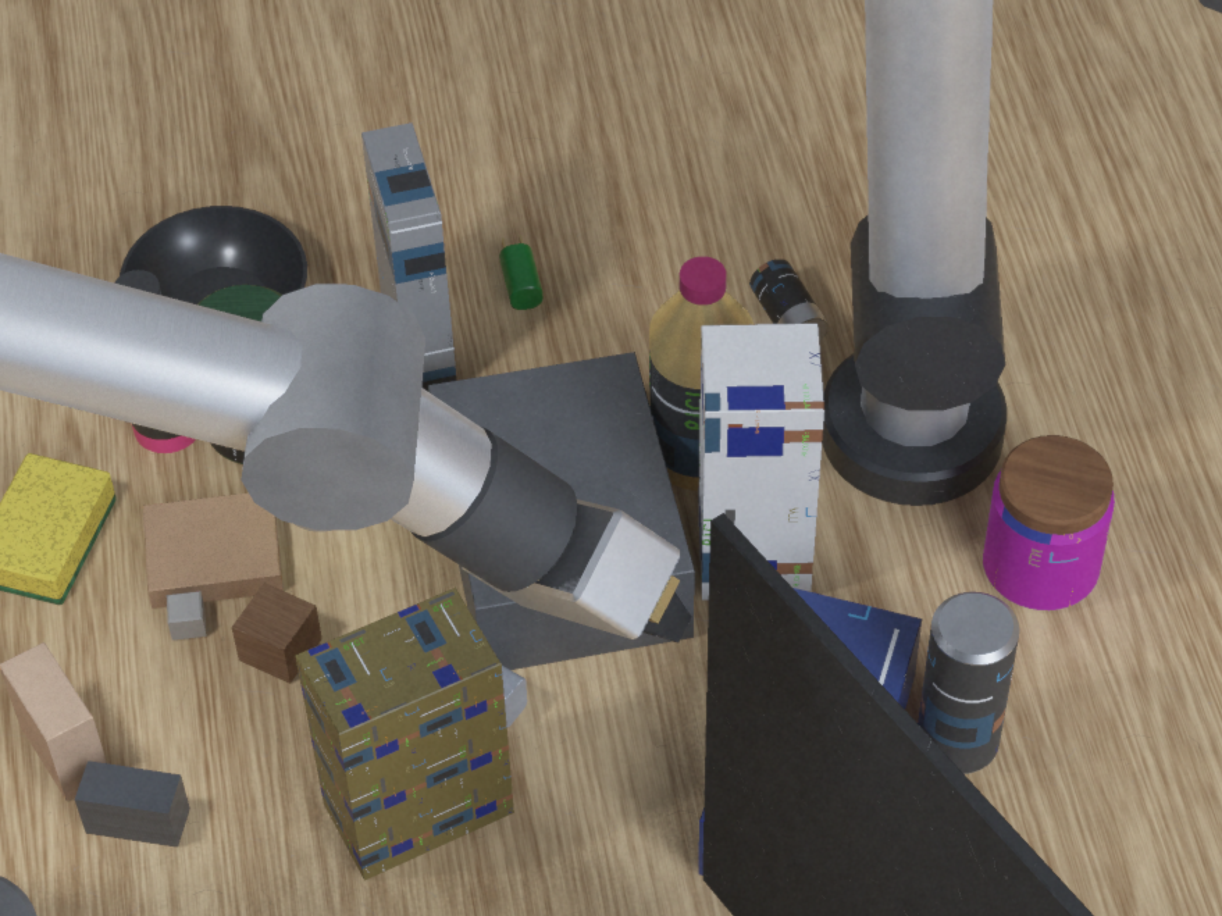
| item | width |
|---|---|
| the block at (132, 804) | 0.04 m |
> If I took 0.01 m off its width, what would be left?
It works out to 0.03 m.
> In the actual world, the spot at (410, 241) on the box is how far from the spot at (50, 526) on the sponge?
0.27 m
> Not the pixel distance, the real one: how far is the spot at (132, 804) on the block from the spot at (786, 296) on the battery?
It comes to 0.52 m.
